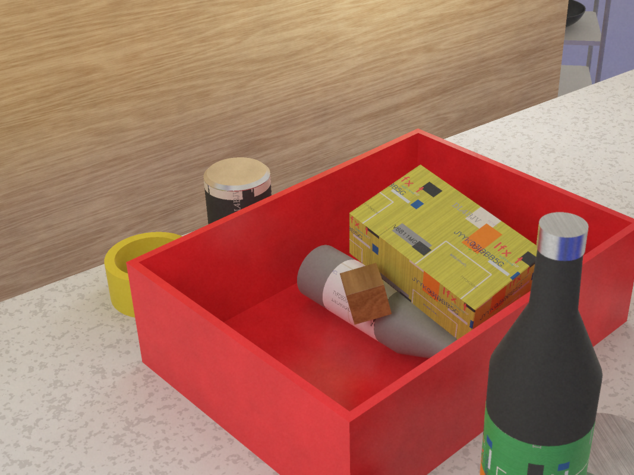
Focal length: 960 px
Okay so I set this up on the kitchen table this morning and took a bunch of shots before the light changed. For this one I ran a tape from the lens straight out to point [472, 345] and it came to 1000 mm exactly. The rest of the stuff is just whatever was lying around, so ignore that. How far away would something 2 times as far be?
That comes to 2000 mm.

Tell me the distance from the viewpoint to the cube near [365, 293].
1135 mm.

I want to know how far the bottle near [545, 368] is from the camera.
781 mm.

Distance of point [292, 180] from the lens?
1851 mm from the camera.

